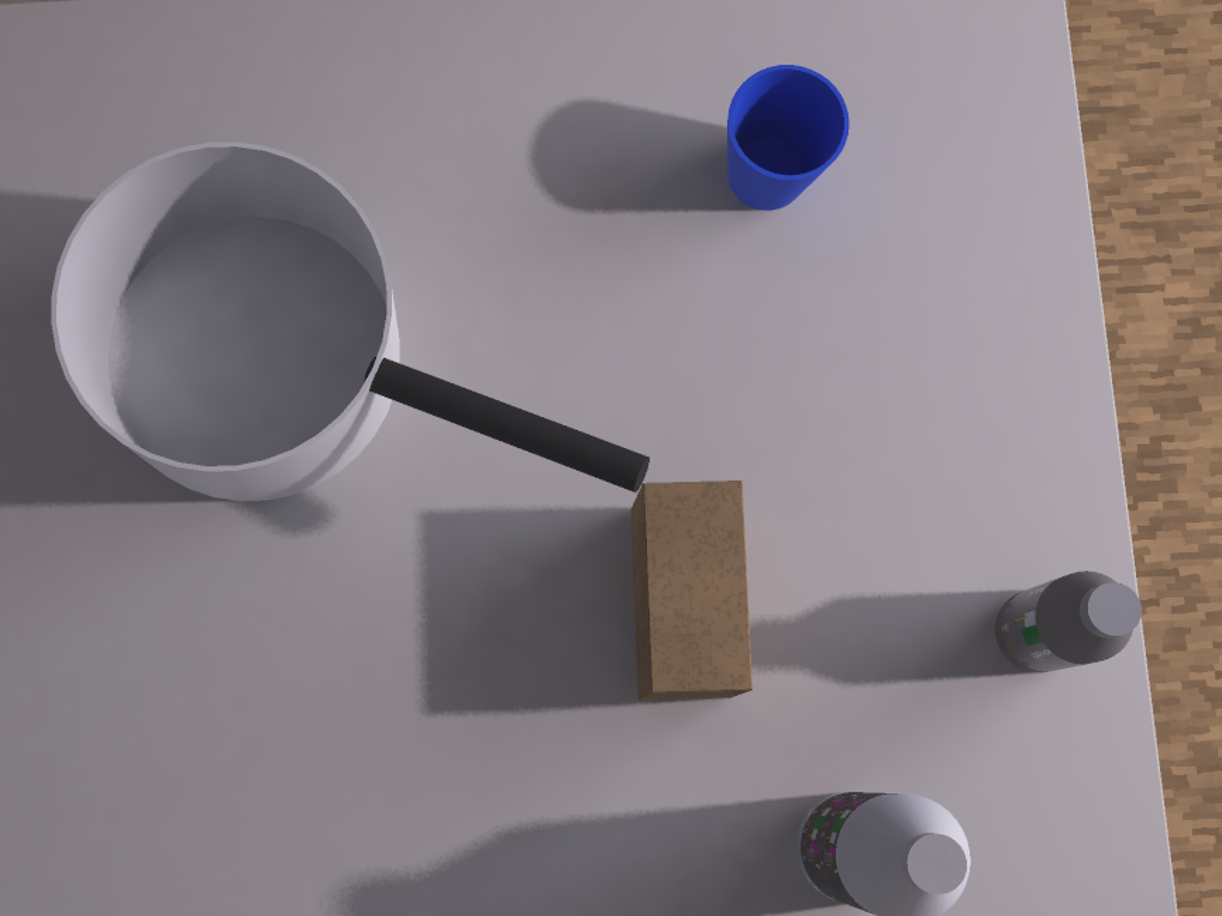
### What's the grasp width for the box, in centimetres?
6.6 cm

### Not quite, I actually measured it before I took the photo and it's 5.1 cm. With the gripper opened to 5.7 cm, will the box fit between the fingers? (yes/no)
Yes

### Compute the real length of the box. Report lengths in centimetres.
9.8 cm end to end.

